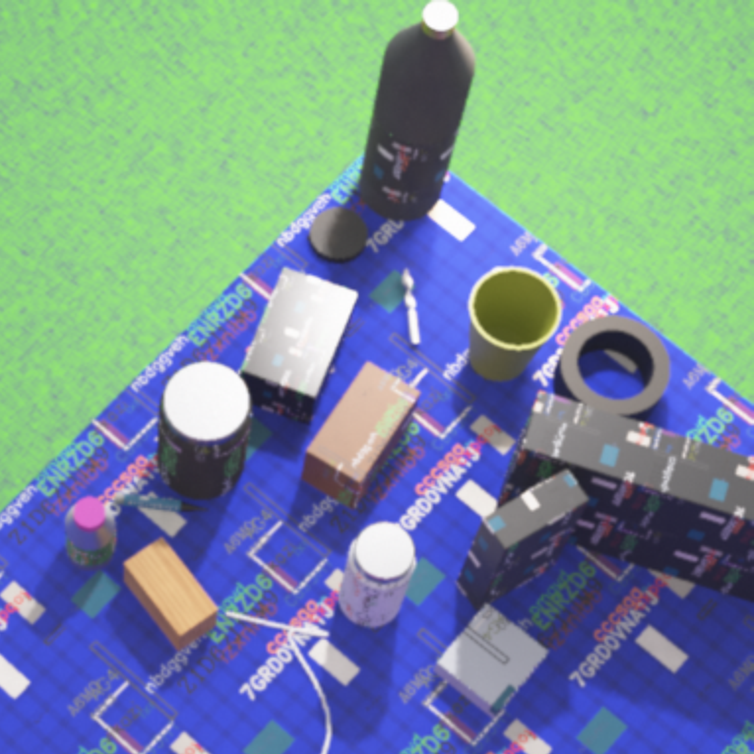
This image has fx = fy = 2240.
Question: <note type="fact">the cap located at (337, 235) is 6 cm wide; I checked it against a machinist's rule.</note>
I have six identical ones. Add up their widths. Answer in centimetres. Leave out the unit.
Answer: 36

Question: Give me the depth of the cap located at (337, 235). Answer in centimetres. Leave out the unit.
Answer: 236

